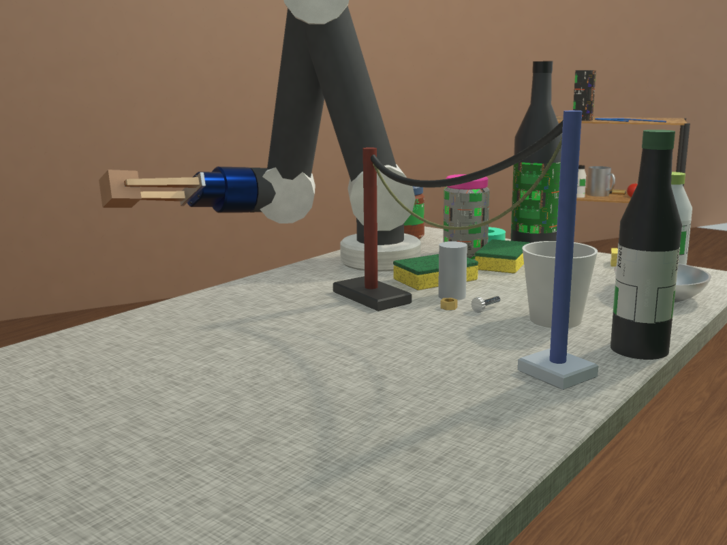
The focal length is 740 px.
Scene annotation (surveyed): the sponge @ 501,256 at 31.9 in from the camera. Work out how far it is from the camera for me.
31.9 in.
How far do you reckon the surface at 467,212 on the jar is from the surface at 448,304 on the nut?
7.7 in.
